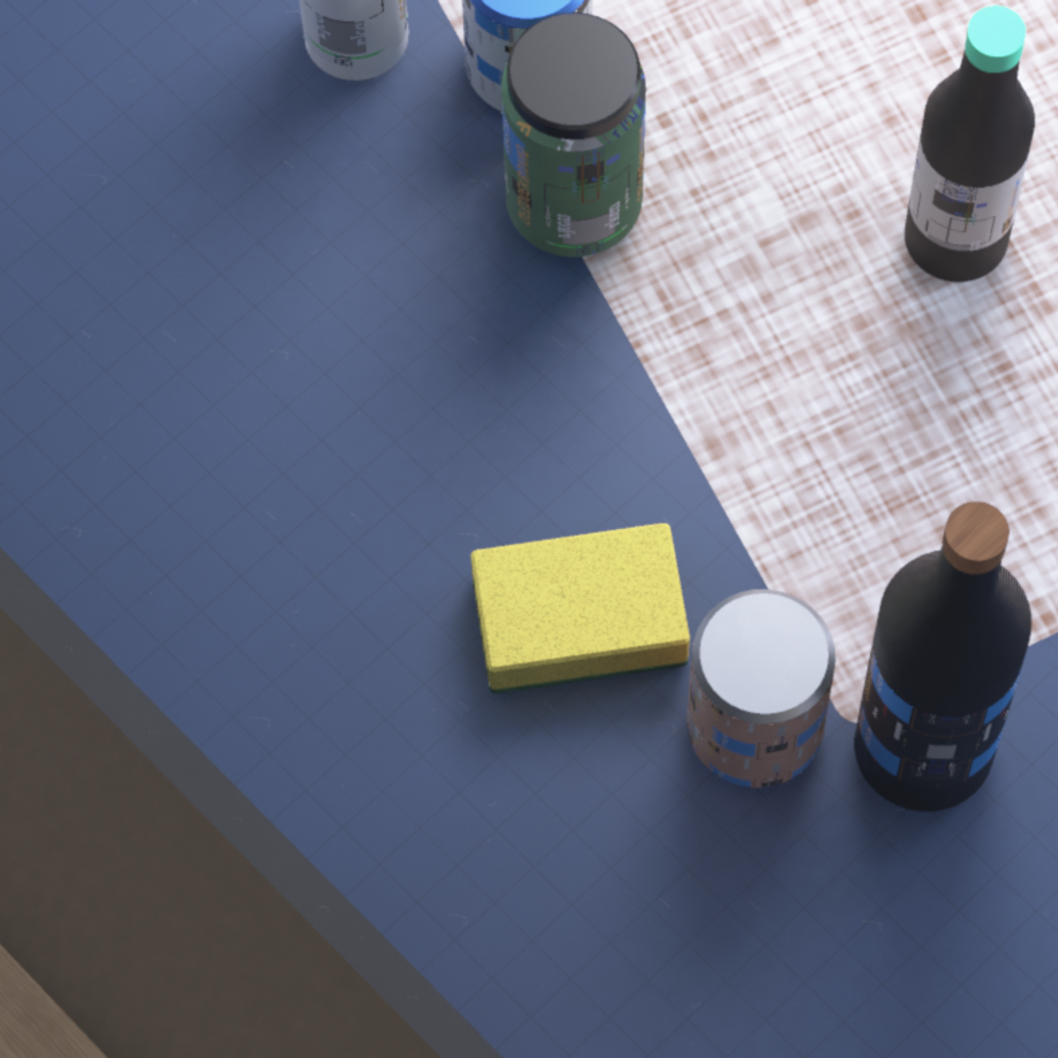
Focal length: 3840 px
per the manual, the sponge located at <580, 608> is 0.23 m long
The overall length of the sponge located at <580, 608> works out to 0.23 m.
